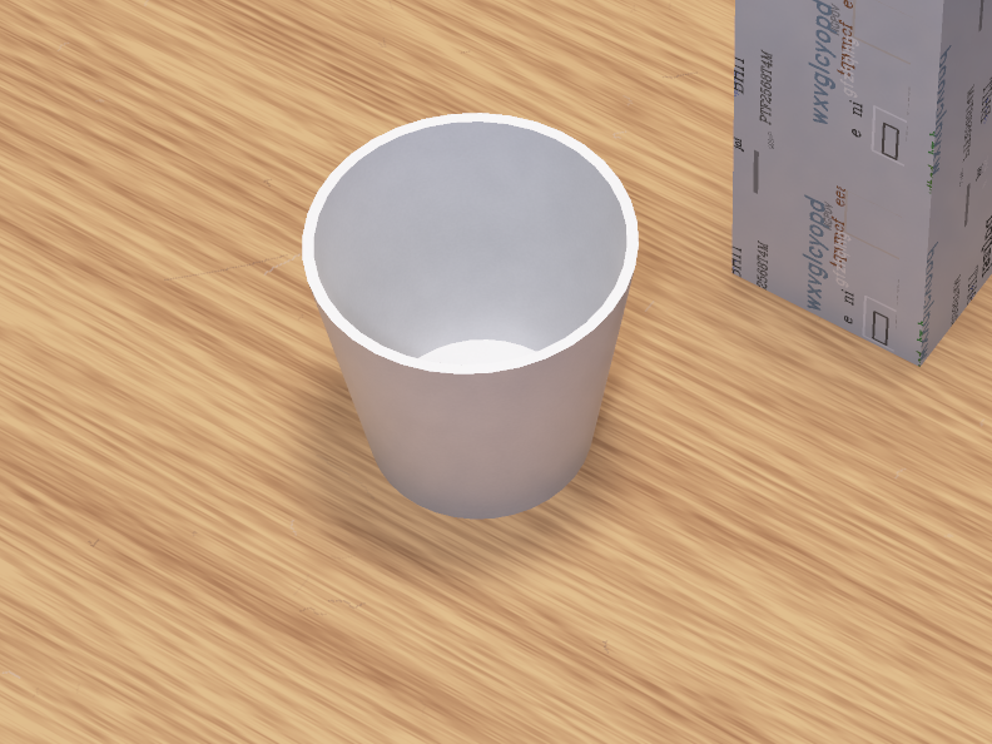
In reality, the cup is 0.08 metres wide.
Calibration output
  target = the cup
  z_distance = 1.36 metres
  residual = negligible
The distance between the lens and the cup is 1.36 metres.
